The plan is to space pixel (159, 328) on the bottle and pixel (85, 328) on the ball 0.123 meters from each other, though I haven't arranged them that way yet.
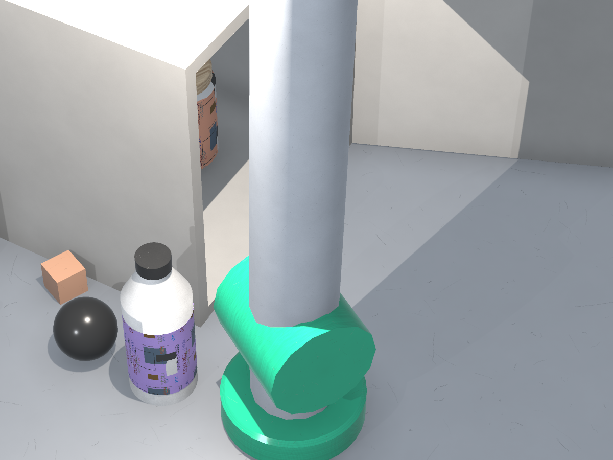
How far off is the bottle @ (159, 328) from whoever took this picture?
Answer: about 1.318 meters
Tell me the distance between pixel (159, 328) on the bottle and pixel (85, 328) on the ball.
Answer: about 0.097 meters
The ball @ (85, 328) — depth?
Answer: about 1.385 meters
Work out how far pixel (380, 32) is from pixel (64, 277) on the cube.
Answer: about 0.375 meters
